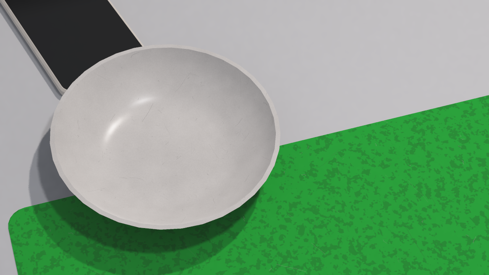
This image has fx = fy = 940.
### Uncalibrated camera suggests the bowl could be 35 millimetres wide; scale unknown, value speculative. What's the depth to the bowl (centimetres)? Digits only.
63.8

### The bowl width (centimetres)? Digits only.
14.7

